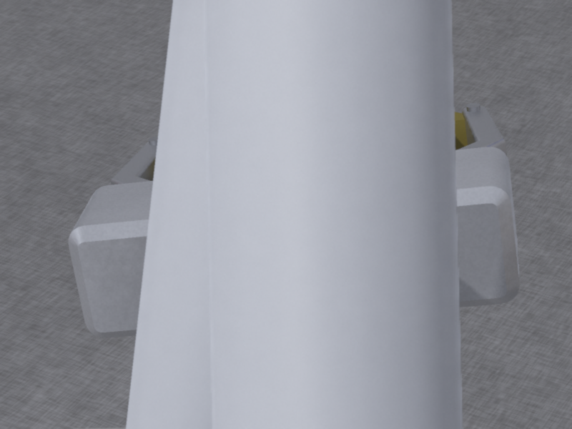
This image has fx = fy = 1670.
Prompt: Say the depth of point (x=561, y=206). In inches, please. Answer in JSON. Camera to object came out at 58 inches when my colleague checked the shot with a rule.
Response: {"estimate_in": 58}

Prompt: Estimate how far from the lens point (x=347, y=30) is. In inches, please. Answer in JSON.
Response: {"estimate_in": 8}

